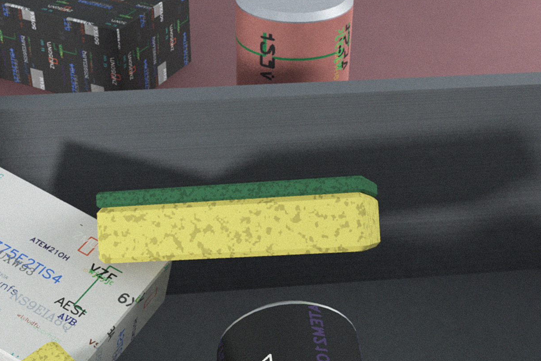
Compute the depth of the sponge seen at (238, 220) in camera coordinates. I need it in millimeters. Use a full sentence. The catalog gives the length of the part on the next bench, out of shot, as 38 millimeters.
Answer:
The distance from the camera to the sponge seen at (238, 220) is 331 millimeters.
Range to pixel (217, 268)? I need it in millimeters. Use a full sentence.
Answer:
The camera sees pixel (217, 268) at a depth of 471 millimeters.
